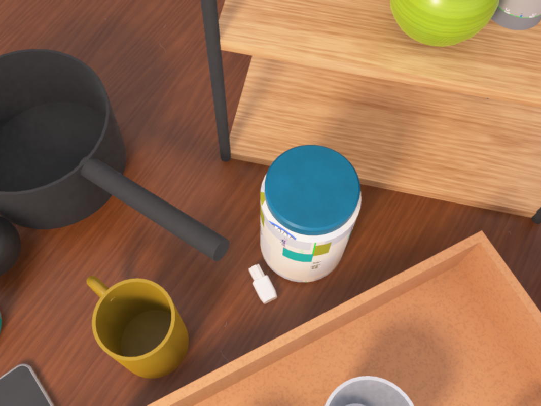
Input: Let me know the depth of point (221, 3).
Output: 77 cm
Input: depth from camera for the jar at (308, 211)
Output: 49.4 cm
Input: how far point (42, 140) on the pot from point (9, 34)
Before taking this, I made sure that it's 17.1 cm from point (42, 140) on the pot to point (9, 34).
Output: 17.1 cm
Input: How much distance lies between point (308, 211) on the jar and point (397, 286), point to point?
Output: 12.3 cm
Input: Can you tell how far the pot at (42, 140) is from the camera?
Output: 67.8 cm
